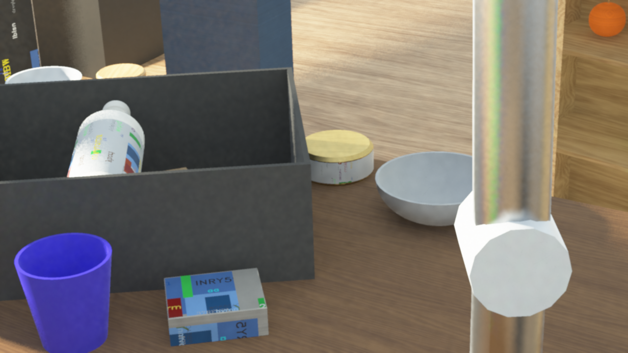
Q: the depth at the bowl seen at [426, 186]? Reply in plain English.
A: 1.256 m.
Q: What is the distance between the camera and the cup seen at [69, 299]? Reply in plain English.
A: It's about 0.966 m away.
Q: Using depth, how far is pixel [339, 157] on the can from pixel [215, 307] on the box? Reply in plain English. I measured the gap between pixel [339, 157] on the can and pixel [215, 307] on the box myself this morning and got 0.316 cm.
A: About 0.316 m, going by the photo. Is 0.316 cm a typo?
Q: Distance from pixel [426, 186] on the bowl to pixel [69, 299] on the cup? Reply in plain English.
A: My estimate is 0.444 m.
